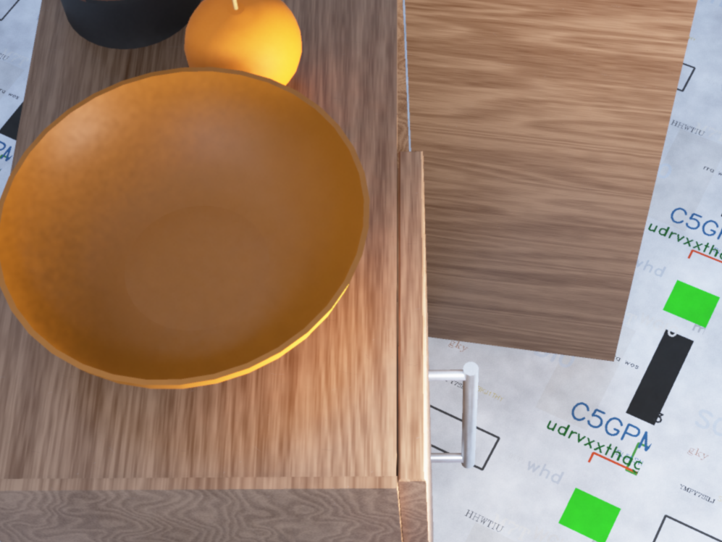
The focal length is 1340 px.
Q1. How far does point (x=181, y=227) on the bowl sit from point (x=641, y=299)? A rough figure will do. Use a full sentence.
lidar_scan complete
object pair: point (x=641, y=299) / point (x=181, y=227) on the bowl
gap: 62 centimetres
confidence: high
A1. Taking depth into account, point (x=181, y=227) on the bowl and point (x=641, y=299) are 62 centimetres apart.

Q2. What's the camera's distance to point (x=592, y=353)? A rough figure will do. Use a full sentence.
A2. The depth of point (x=592, y=353) is 110 centimetres.

